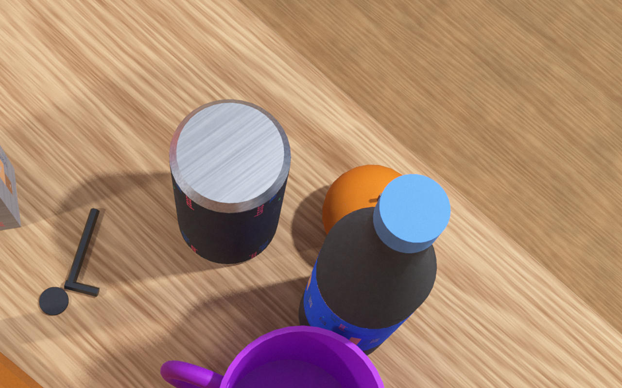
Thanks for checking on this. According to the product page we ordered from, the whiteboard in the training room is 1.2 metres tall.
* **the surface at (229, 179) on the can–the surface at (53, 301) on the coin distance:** 0.167 metres
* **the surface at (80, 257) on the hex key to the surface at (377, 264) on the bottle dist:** 0.246 metres
